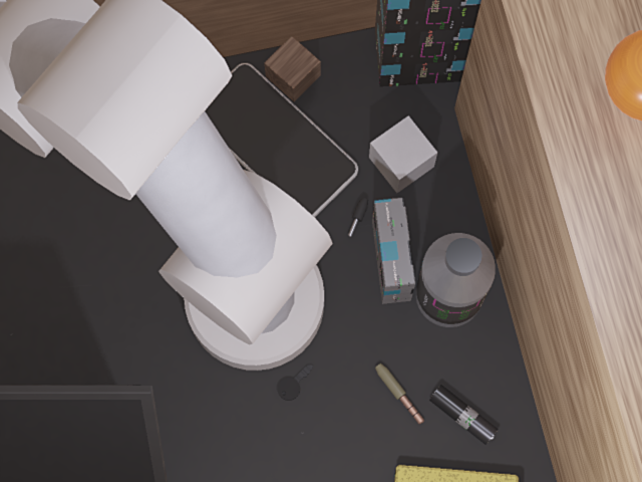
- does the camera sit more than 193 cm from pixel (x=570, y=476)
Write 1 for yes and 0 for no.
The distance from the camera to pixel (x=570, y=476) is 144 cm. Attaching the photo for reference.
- 0
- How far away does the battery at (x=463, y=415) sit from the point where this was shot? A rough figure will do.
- 152 cm
